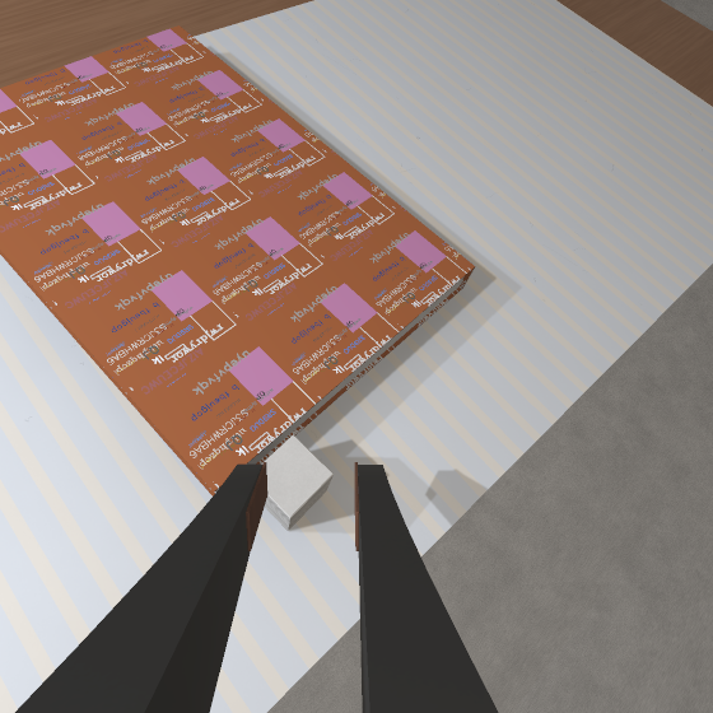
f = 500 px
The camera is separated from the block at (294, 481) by 0.185 m.
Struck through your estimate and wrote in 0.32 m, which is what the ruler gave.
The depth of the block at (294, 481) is 0.32 m.
